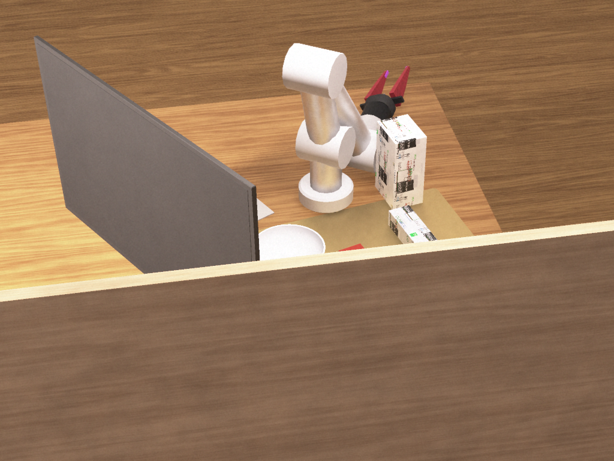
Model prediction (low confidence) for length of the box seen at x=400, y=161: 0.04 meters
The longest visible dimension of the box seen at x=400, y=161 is 0.18 meters.
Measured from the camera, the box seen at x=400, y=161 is 2.11 meters away.
